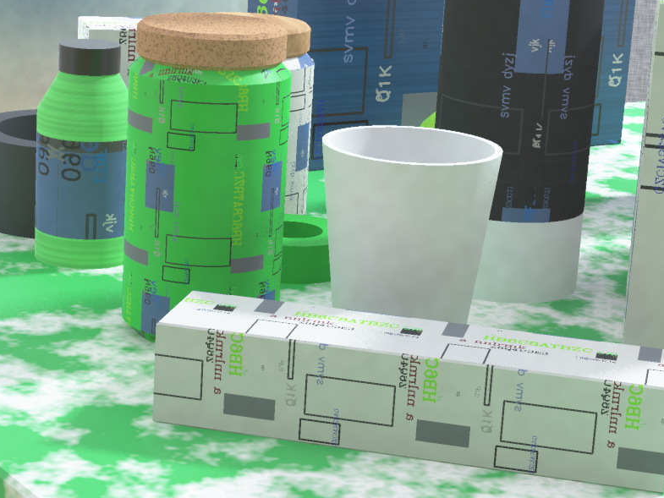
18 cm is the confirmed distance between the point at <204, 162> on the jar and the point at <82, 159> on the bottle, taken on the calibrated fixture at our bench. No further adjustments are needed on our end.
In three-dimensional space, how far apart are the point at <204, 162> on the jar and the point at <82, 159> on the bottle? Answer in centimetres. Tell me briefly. I get 18 cm.
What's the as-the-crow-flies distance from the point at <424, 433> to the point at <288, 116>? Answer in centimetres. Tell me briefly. 22.5 cm
